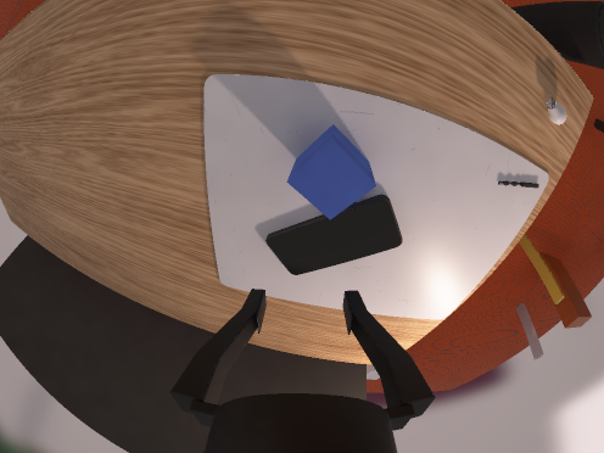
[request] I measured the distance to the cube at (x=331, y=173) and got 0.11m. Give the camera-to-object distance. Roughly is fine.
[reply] 0.11m
